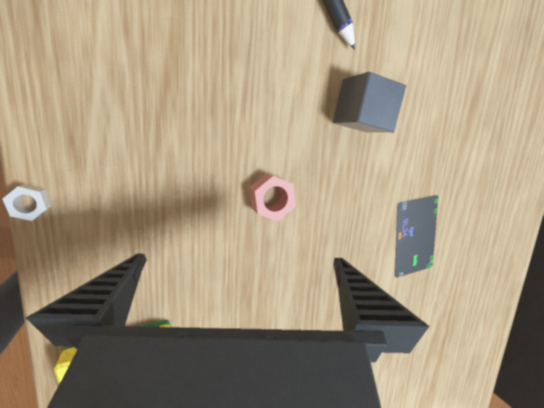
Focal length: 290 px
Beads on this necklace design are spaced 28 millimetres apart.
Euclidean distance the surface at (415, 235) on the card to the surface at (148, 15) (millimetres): 306
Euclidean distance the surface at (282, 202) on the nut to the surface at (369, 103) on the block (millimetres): 100
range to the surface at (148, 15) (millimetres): 184
